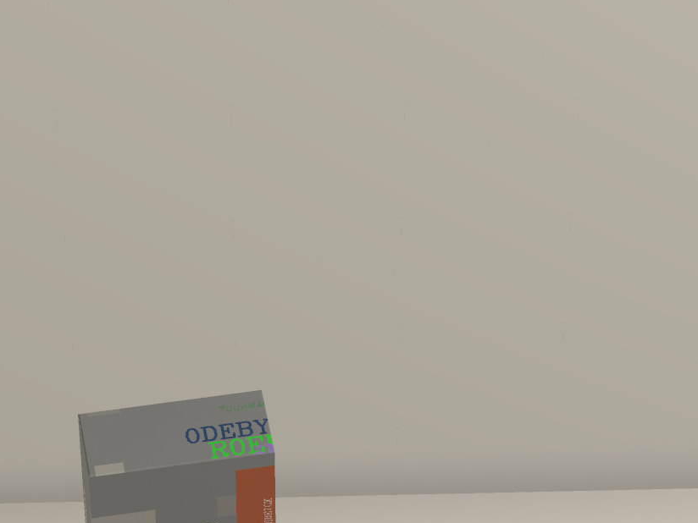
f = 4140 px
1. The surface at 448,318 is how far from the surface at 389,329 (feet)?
0.1 ft
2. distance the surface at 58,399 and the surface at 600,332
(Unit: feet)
0.9 ft
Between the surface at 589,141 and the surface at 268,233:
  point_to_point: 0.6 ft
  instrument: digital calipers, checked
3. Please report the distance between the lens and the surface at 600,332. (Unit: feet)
7.6 ft
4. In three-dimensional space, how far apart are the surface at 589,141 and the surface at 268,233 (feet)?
0.6 ft
